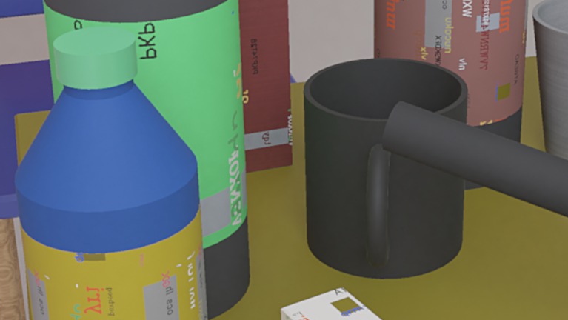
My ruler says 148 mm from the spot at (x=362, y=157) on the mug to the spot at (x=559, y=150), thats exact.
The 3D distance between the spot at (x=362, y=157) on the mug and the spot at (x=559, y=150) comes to 148 mm.
